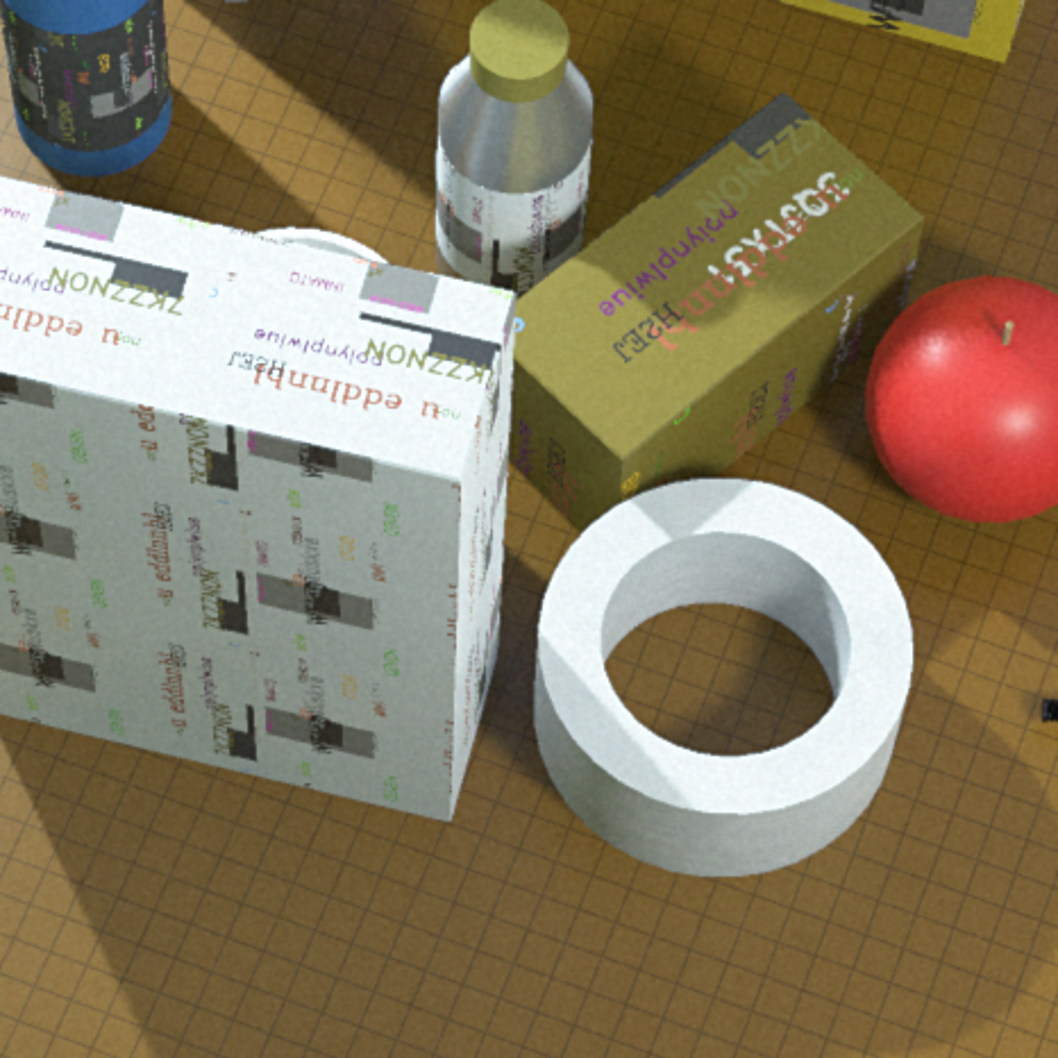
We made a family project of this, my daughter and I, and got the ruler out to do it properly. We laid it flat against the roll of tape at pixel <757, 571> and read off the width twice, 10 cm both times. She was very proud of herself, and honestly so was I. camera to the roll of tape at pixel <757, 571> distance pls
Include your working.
True size ≈ 10.0 cm (your figure)
Endpoints: (538, 644), (902, 710)
Size in pixels = √((902 − 538)² + (710 − 644)²) = 370 px
Focal length ≈ 4180 px
Depth = focal length × true size / size in pixels = 4180 × 10.0 / 370 = 113.0 cm
